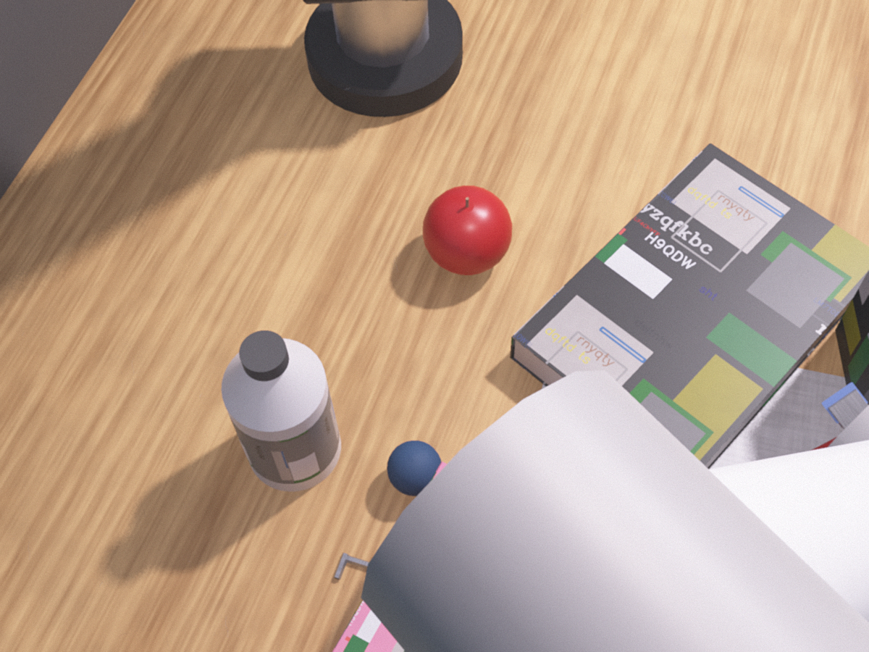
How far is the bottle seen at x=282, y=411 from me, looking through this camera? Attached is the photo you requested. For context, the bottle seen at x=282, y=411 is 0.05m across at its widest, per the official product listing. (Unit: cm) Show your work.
True size ≈ 5.0 cm, as given
Edge pixels: (235, 429), (329, 390)
Size in the image = √((329 − 235)² + (429 − 390)²) = 102 px
Focal length ≈ 1160 px
Distance = focal length × true size ÷ size in the image = 1160 × 5.0 ÷ 102 = 56.9 cm
